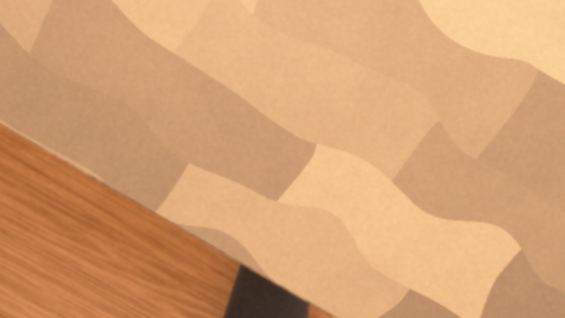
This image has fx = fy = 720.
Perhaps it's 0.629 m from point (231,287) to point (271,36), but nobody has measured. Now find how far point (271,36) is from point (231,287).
about 0.526 m

